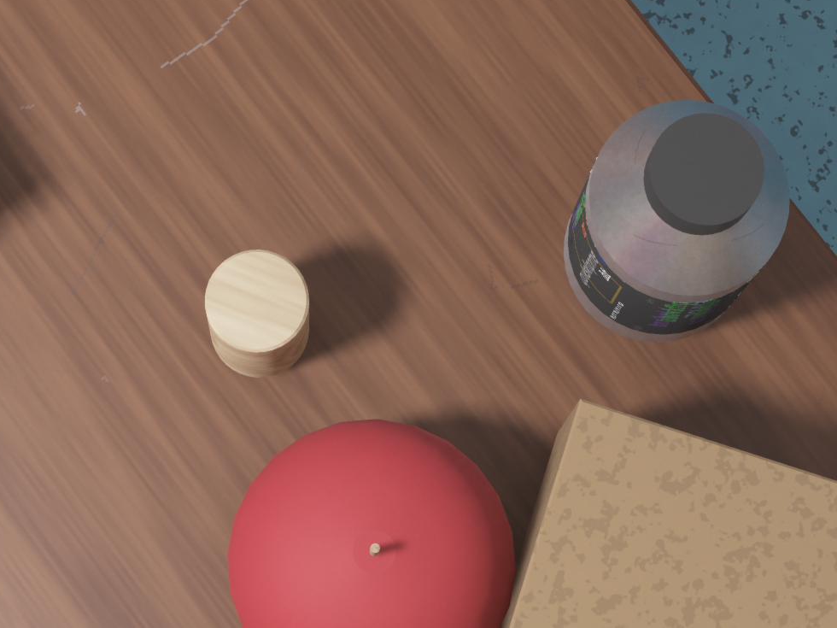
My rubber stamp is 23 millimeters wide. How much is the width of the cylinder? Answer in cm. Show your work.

Depth ≈ 79.1 cm
Opposite edges: (207, 313), (308, 313)
Apparent span = 308 - 207 = 101 px
Focal length ≈ 2810 px
Physical span = depth · apparent span / focal length = 79.1 · 101 / 2810 = 2.8 cm
